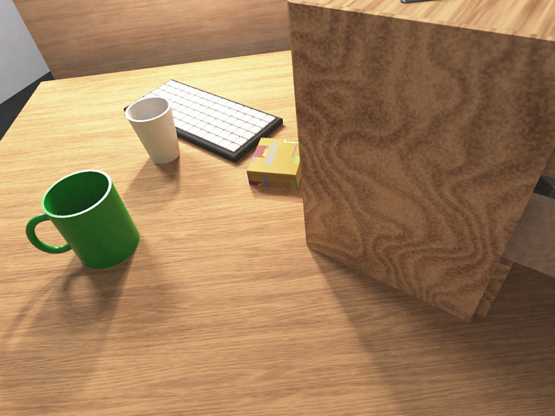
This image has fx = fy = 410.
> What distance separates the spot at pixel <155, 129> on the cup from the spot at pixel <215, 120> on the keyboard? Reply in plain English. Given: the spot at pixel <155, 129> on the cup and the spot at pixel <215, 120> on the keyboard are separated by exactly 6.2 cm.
It comes to 6.2 cm.
